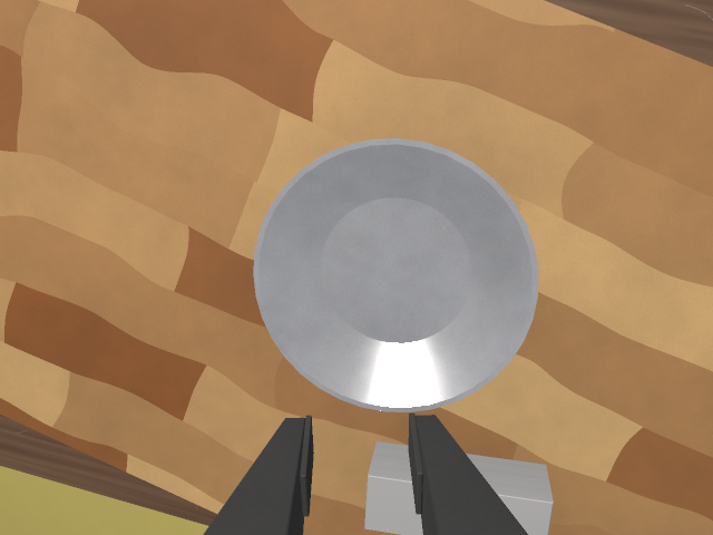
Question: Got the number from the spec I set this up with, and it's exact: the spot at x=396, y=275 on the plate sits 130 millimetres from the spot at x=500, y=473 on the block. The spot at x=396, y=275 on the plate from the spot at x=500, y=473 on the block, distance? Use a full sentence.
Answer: The segment joining the spot at x=396, y=275 on the plate and the spot at x=500, y=473 on the block has a length of 130 millimetres.

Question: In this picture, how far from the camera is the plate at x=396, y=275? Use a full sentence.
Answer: The range from the camera to the plate at x=396, y=275 is 362 millimetres.

